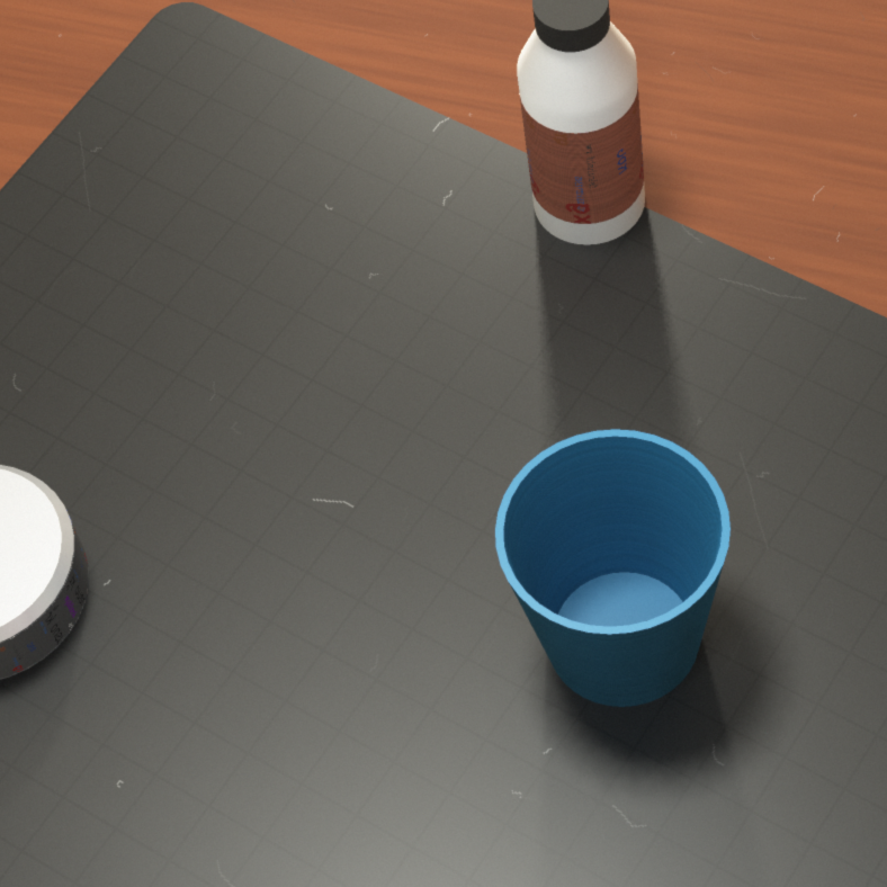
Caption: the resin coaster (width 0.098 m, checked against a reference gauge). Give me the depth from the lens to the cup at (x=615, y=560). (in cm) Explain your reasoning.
Physical size ≈ 8.4 cm
Edge pixels: (526, 613), (726, 508)
Size in pixels = √((726 − 526)² + (613 − 508)²) = 226 px
Focal length ≈ 2580 px
Distance = focal length × physical size / size in pixels = 2580 × 8.4 / 226 = 95.9 cm
